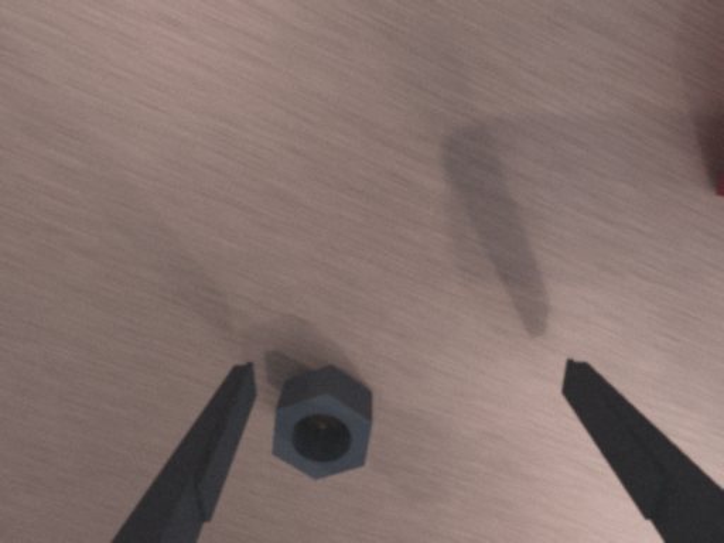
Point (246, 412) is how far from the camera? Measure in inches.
4.3

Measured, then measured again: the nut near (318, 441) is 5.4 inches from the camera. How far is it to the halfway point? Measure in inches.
2.7

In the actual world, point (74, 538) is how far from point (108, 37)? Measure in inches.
6.6

